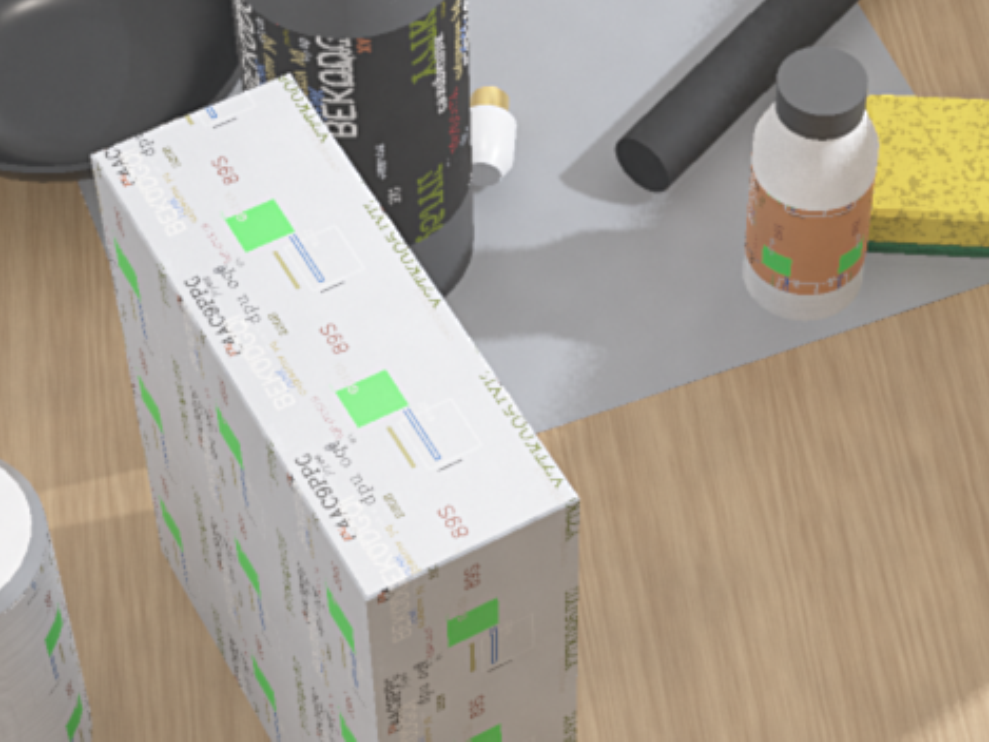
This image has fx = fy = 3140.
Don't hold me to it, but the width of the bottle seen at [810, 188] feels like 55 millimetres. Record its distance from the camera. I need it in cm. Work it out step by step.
Physical size: about 4.1 cm
Endpoints: (752, 178), (873, 189)
Size in pixels = sqrt((873 - 752)^2 + (189 - 178)^2) = 121 px
Distance = focal length * physical size / size in pixels = 3140 * 4.1 / 121 = 106.4 cm
